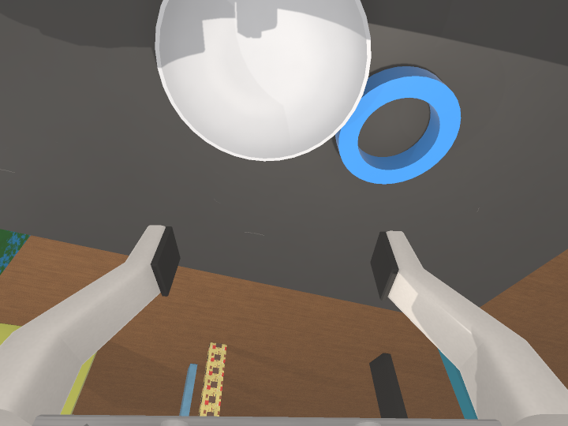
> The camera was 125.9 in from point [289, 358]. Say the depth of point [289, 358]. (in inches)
125.9
